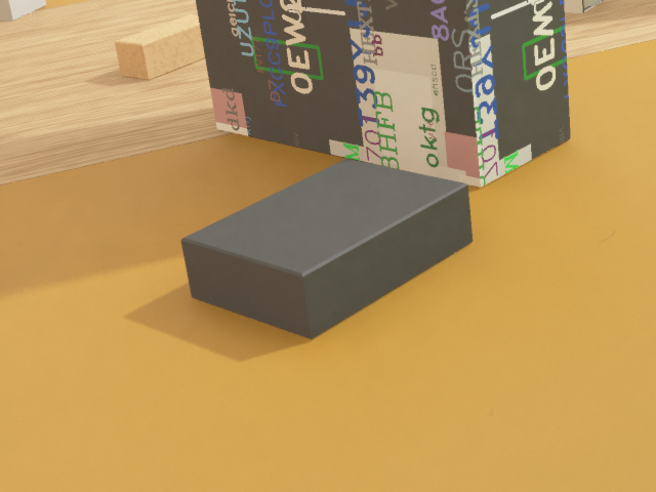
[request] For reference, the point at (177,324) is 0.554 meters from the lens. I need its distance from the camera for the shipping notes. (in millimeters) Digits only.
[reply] 554
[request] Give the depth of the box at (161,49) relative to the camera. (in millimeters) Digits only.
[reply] 929
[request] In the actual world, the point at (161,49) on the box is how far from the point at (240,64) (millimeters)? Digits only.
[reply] 190
